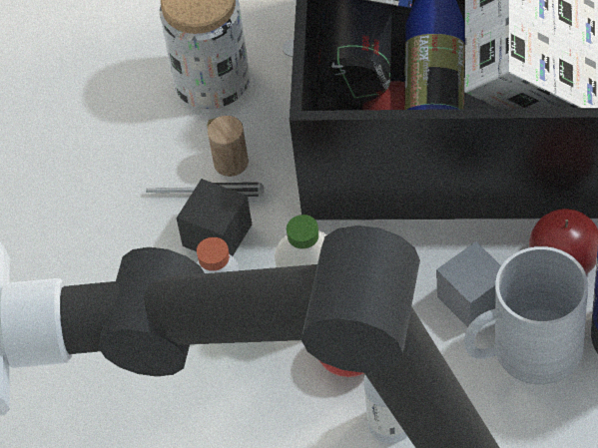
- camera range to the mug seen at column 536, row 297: 200 cm
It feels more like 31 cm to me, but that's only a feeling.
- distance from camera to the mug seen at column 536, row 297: 200 cm
